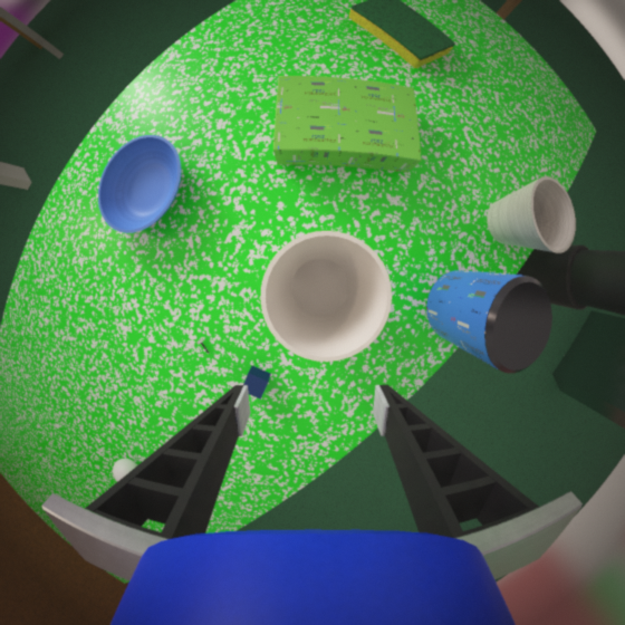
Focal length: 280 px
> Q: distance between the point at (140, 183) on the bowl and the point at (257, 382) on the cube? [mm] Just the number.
242
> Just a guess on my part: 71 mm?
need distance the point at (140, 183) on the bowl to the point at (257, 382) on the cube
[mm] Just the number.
242
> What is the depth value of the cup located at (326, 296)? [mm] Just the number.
260
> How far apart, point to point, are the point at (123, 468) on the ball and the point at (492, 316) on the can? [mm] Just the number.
431
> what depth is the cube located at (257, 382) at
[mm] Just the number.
255
